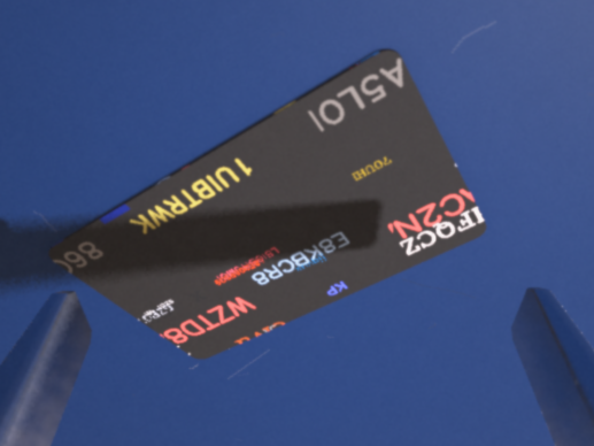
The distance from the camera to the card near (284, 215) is 11.1 cm.
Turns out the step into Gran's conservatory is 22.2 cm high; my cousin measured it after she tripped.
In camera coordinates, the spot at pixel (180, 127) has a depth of 9.6 cm.
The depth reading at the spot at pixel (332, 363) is 15.3 cm.
